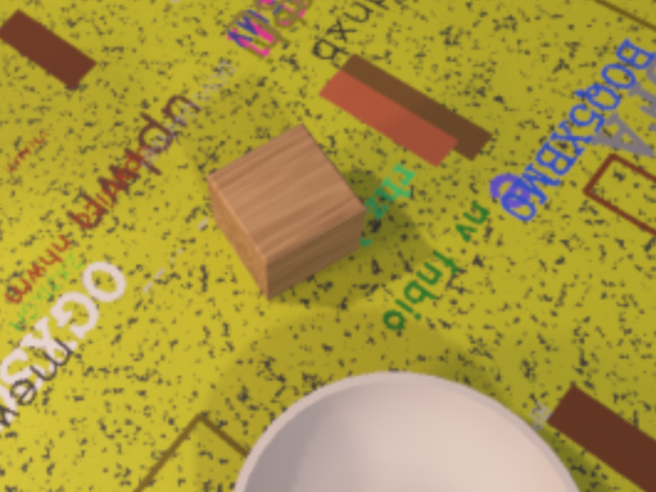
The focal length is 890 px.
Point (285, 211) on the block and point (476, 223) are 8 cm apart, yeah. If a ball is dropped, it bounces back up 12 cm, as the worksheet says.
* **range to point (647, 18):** 38 cm
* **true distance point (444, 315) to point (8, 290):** 16 cm
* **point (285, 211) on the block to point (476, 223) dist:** 8 cm
